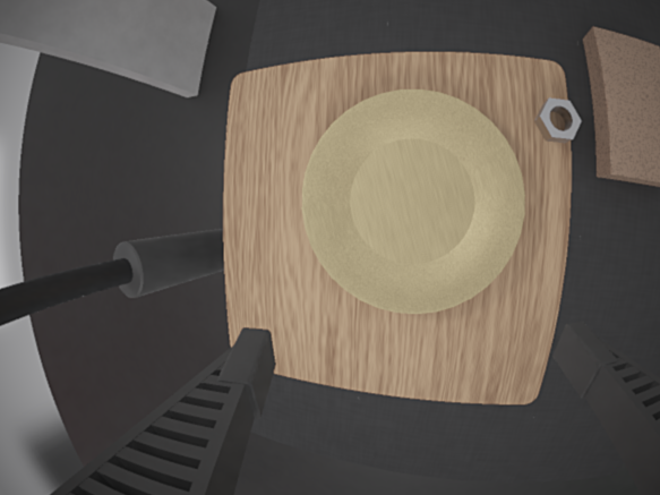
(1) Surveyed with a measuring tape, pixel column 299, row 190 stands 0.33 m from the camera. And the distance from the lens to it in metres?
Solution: The camera is 0.33 m from pixel column 299, row 190.
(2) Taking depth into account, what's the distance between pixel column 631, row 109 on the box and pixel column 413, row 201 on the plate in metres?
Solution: Straight line: 0.246 m.
